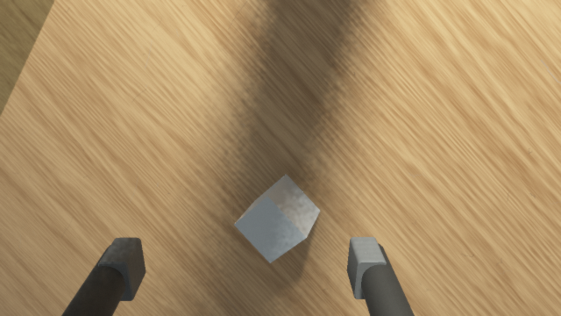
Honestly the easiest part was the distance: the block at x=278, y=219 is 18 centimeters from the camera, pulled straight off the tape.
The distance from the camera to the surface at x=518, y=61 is 14.7 centimeters.
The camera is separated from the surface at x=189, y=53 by 19.6 centimeters.
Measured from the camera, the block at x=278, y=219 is 18 centimeters away.
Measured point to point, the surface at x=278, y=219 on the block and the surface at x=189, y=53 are 9.8 centimeters apart.
